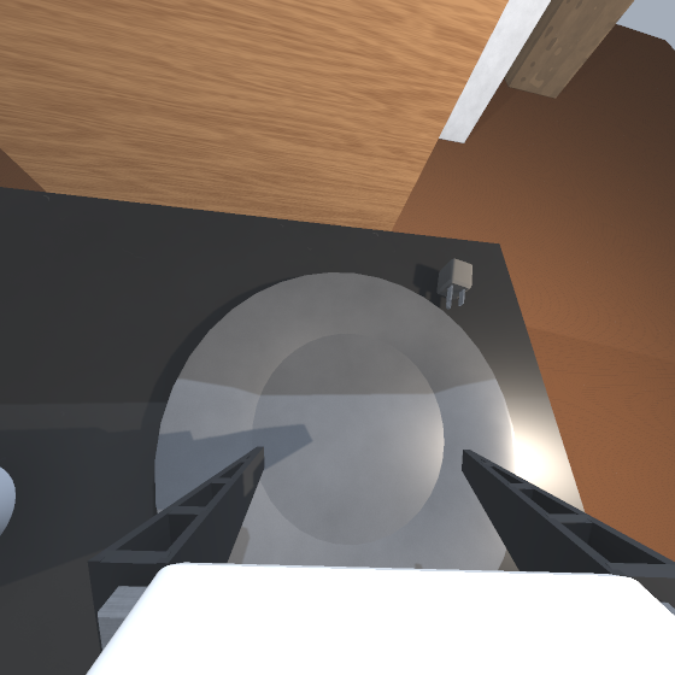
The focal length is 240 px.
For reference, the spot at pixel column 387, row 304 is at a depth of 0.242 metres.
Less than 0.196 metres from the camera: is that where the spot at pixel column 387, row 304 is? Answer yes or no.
no
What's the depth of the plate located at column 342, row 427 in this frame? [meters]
0.203 metres
